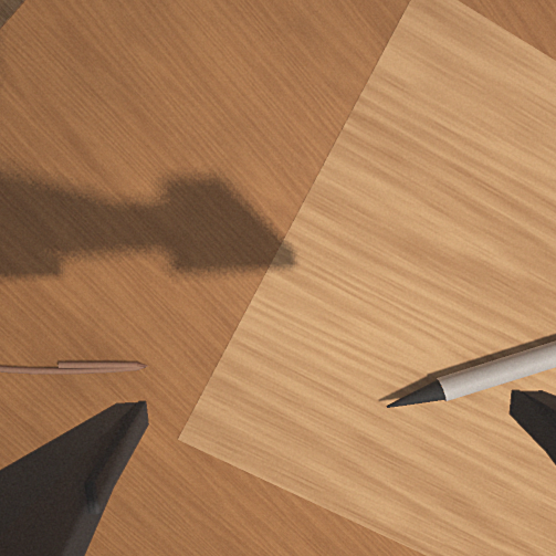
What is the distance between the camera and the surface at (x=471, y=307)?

23.8 centimetres

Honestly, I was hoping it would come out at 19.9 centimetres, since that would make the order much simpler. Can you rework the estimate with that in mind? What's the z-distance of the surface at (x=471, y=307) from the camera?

23.8 centimetres

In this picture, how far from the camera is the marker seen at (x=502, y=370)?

23.1 centimetres

